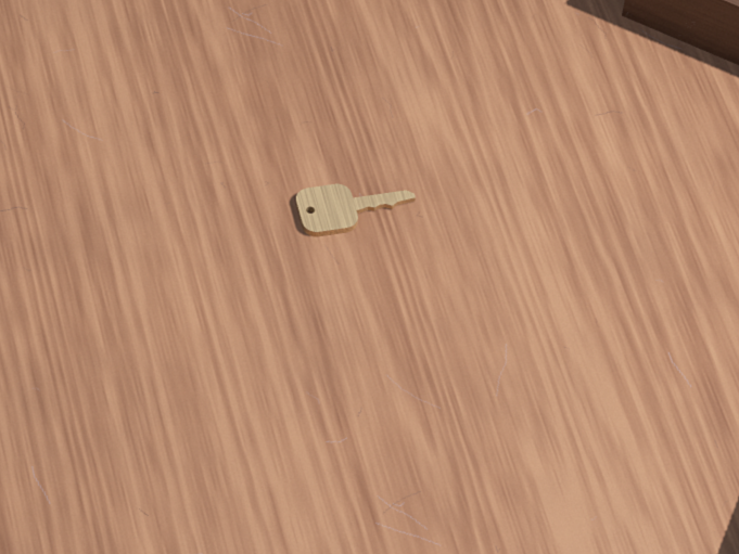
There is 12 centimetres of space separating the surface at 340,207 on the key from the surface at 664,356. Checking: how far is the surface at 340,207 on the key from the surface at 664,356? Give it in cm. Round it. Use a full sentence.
The distance from the surface at 340,207 on the key to the surface at 664,356 is 12 centimetres.
